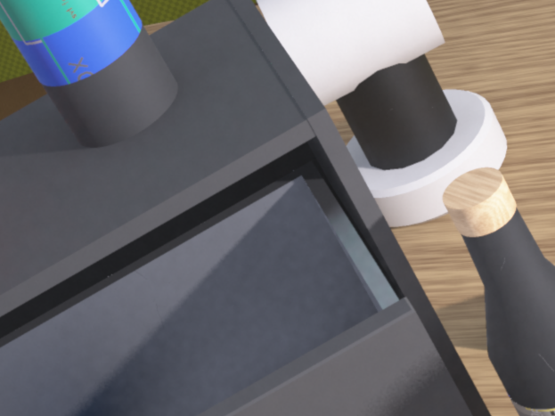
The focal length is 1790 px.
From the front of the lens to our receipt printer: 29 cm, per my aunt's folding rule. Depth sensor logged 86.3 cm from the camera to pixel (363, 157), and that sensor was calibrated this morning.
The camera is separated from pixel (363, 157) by 86.3 cm.
